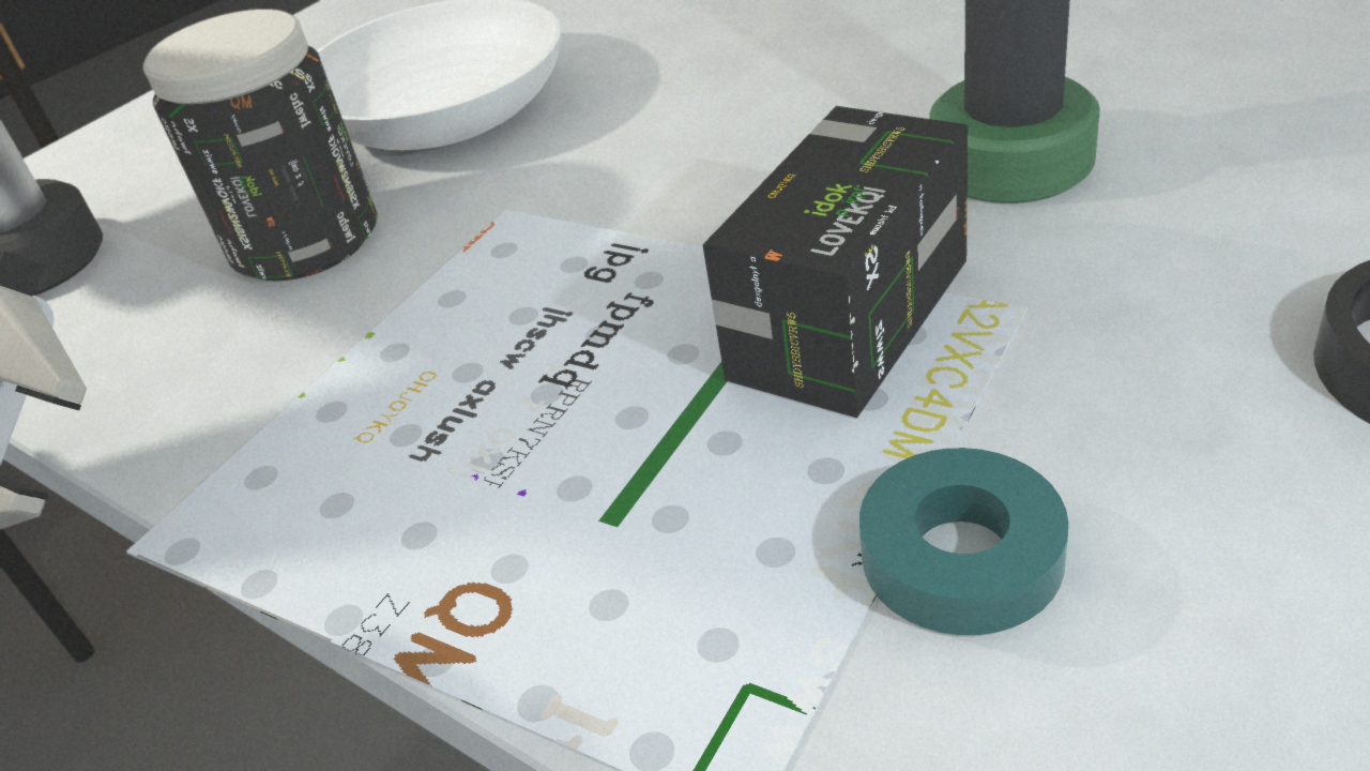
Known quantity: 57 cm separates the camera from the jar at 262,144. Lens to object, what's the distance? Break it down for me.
Depth: about 57.0 cm, as given
Answer: 57.0 cm
